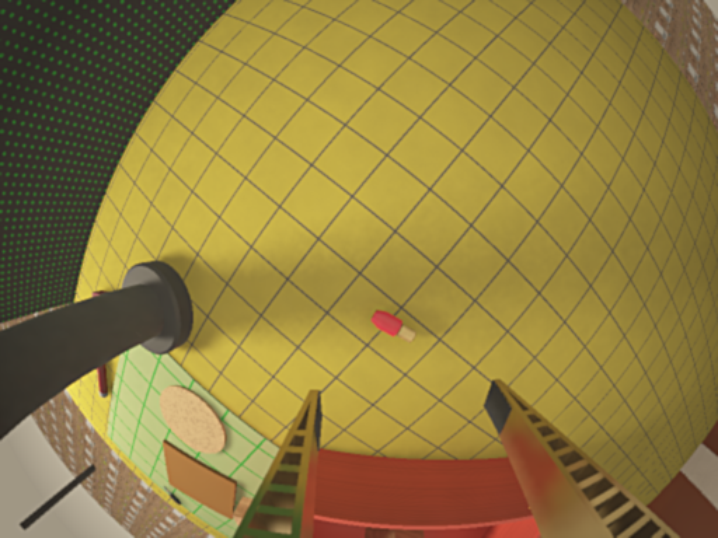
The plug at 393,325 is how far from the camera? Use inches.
I'd estimate 7.7 inches.
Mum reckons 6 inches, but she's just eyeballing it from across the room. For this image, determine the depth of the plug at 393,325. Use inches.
7.7 inches or so.
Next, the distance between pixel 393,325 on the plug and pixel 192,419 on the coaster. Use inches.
That's roughly 9.5 inches.
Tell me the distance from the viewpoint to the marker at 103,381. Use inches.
I'd say 10 inches.
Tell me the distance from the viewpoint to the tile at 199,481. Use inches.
It's about 10.1 inches away.
